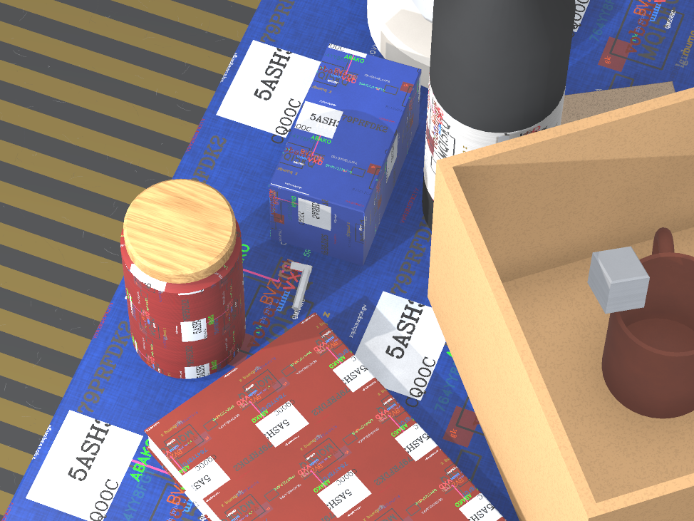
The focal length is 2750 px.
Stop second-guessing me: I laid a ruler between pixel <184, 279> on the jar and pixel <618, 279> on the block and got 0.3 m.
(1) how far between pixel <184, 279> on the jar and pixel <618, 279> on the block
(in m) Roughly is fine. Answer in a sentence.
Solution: The vector from pixel <184, 279> on the jar to pixel <618, 279> on the block has a length of 0.3 m.
